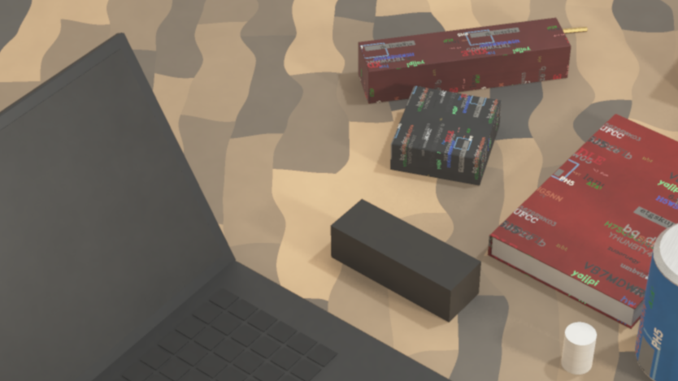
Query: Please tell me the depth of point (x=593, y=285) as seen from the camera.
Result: I'd say 1.133 metres.
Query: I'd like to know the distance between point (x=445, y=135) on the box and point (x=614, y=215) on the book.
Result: I get 0.16 metres.
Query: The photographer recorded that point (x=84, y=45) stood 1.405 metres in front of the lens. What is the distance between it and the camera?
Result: That's 1.405 metres.
